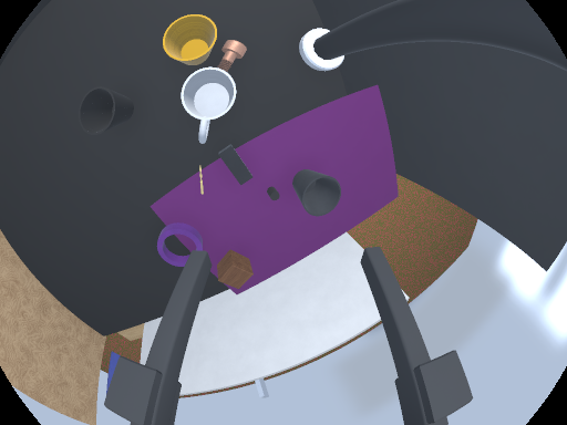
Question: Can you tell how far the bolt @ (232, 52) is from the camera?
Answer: Around 23.9 cm.

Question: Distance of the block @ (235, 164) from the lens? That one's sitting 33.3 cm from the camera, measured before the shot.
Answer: 33.3 cm.

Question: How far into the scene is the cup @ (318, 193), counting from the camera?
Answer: Around 40.6 cm.

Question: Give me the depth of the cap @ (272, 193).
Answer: Around 37.2 cm.

